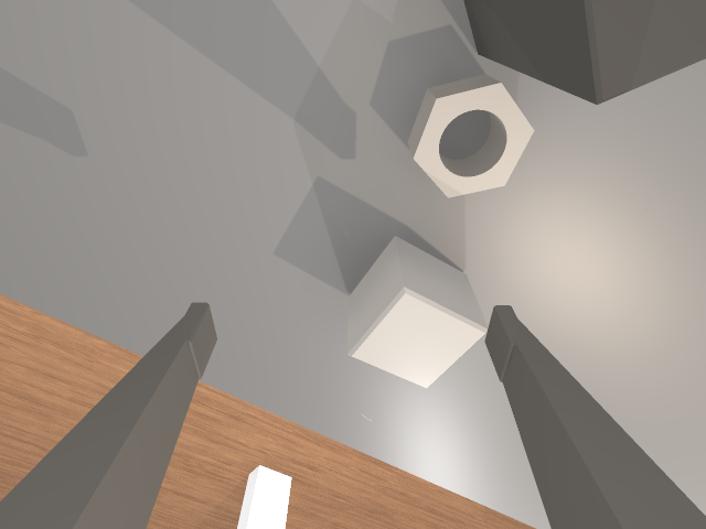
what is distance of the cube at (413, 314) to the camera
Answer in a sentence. I'd say 0.162 meters.
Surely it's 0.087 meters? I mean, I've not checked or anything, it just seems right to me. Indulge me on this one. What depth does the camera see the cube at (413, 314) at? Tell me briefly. Around 0.162 meters.
